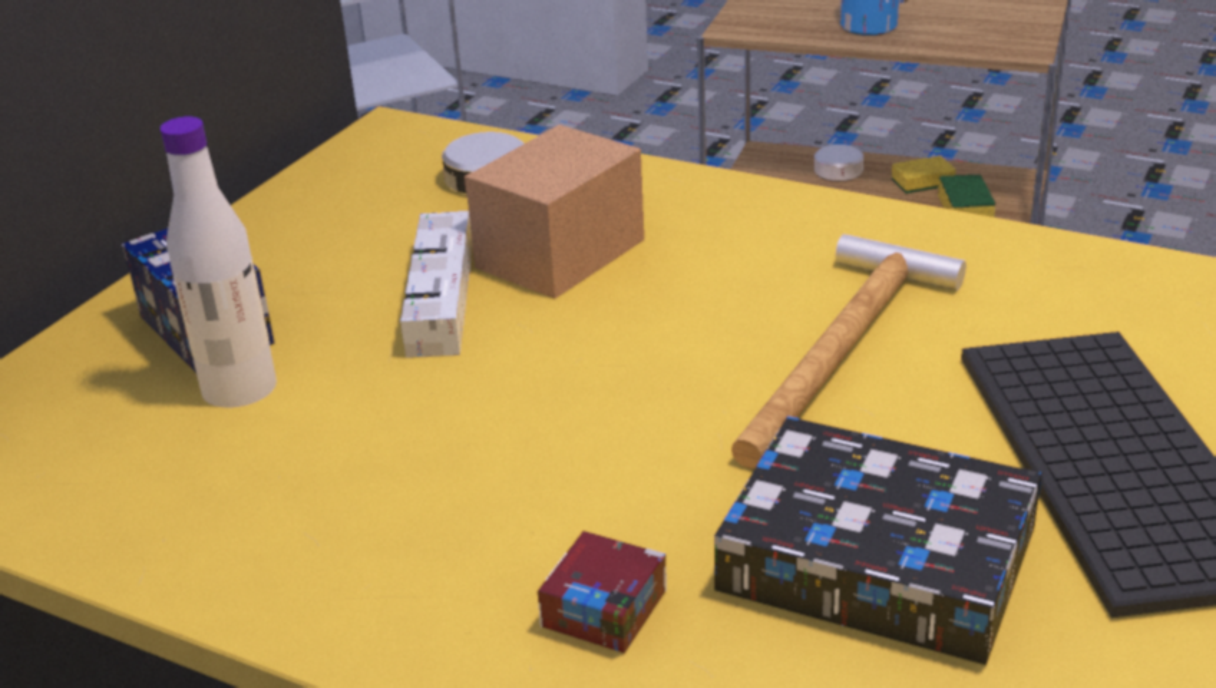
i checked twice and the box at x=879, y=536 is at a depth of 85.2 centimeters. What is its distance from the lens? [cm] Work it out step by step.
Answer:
Distance from the camera = 85.2 cm (given)
No estimate is needed, so the answer is 85.2 cm.
